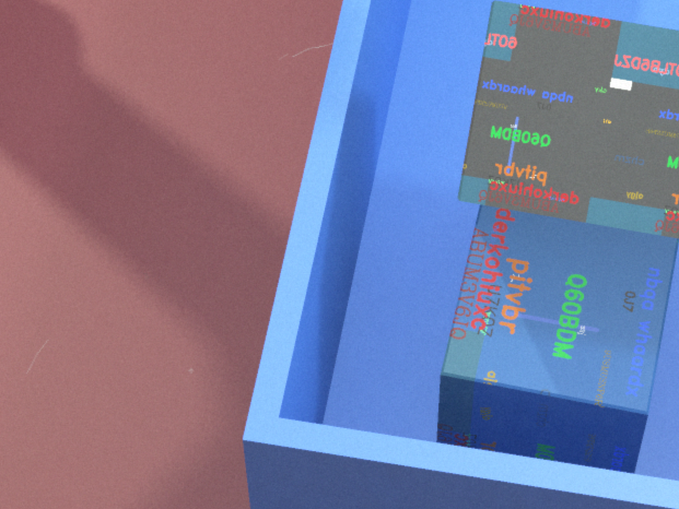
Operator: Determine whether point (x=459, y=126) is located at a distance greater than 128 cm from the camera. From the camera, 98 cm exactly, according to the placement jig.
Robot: no
